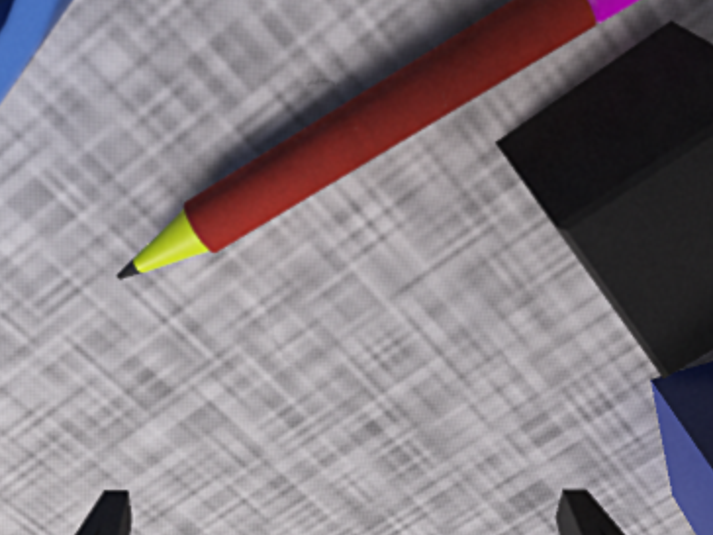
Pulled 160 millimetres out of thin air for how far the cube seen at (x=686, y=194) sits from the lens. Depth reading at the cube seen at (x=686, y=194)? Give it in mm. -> 135
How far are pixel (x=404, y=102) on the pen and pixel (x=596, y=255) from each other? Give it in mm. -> 40
